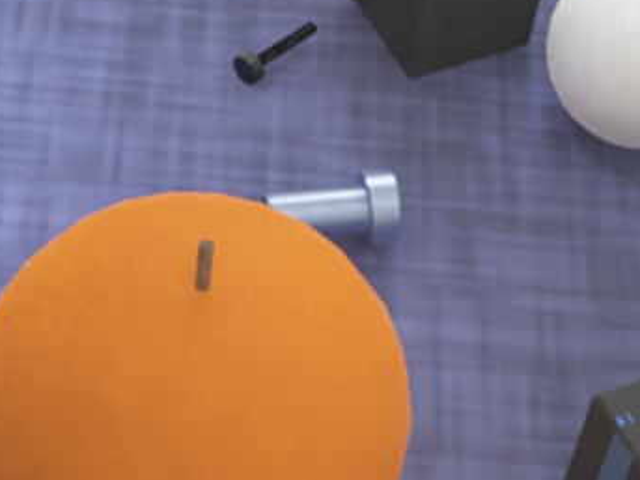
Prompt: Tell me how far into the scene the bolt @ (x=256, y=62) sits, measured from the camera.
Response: around 46.3 centimeters

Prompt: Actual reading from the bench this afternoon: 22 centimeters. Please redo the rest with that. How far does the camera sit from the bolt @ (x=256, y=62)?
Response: 22 centimeters

